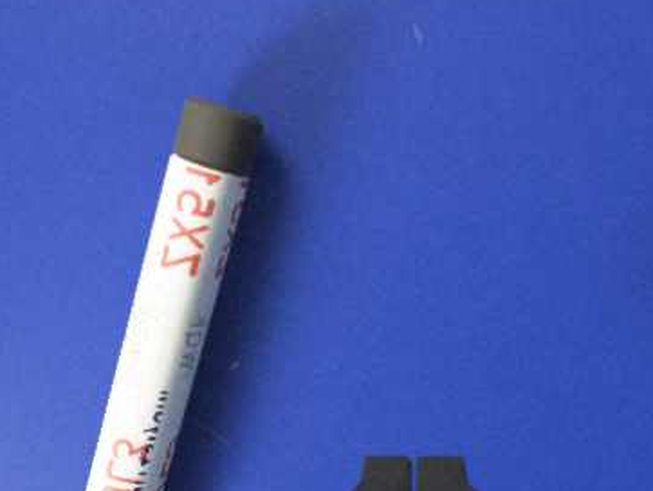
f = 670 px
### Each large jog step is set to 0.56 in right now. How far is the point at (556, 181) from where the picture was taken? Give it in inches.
The point at (556, 181) sits about 4.6 in away.

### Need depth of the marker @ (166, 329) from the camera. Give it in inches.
The marker @ (166, 329) sits about 4.5 in away.

